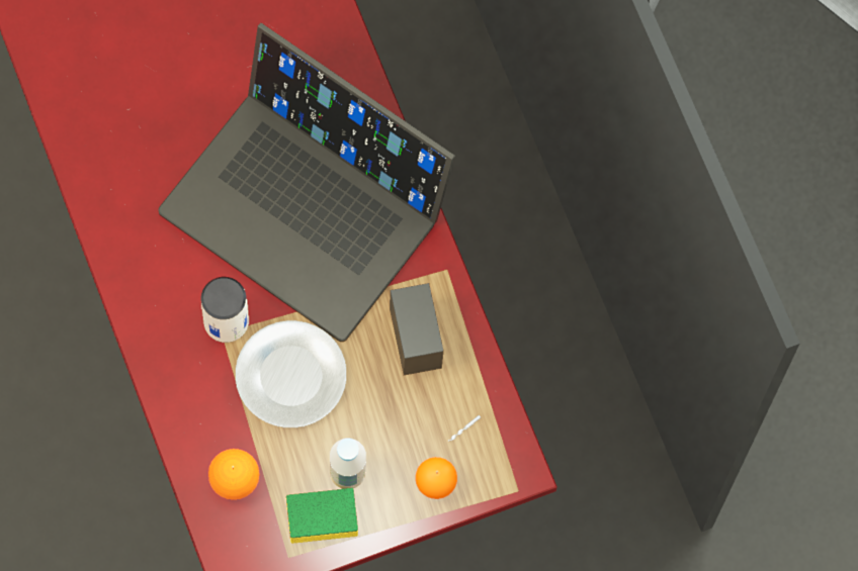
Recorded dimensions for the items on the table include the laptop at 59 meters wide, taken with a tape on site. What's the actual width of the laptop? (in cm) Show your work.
59 meters can't be right, so I'll go by the picture.
Depth ≈ 480.2 cm
Edges: (222, 128), (409, 257)
Size in pixels = √((409 - 222)² + (257 - 128)²) = 227 px
Focal length ≈ 3190 px
Actual size = depth · size in pixels / focal length = 480.2 · 227 / 3190 = 34.2 cm
